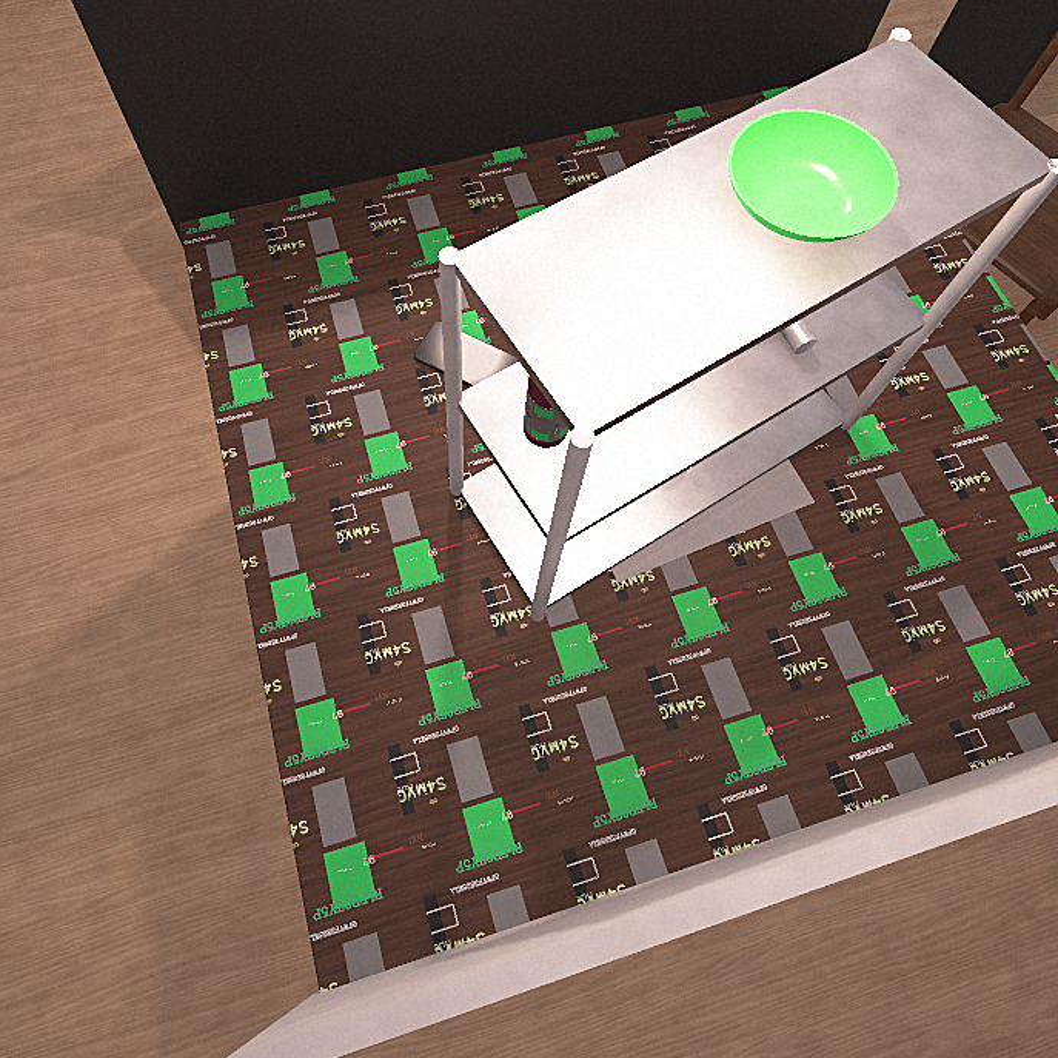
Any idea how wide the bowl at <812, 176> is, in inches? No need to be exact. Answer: 5 inches
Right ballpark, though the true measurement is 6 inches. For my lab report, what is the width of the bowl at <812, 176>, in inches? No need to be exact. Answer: 6 inches
